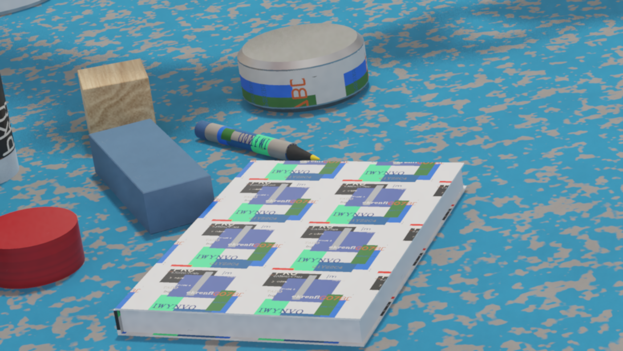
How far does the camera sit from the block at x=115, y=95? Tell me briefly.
1193 mm or so.

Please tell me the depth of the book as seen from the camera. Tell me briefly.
Looks like 979 mm.

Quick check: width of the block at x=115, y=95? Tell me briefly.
I'd estimate 43 mm.

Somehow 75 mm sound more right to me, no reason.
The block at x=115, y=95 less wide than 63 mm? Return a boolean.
true

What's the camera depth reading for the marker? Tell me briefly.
Approximately 1157 mm.

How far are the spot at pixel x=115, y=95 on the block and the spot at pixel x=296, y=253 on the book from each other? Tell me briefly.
I get 261 mm.

